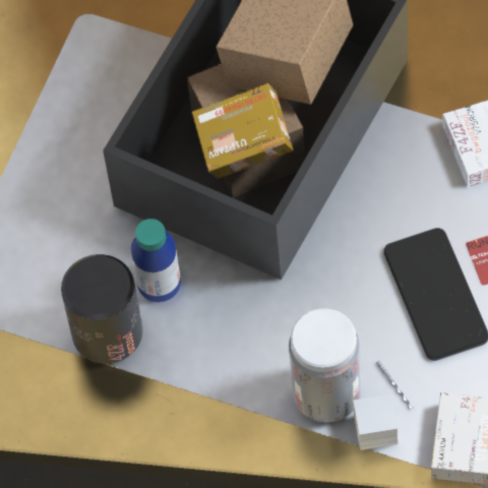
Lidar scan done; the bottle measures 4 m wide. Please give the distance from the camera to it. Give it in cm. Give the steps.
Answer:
4 m can't be right, so I'll go by the picture.
True span ≈ 4.5 cm
Opposite edges: (133, 264), (176, 256)
Span in pixels = √((176 - 133)² + (264 - 256)²) = 44 px
Focal length ≈ 2990 px
Depth = focal length · true span / span in pixels = 2990 · 4.5 / 44 = 305.8 cm
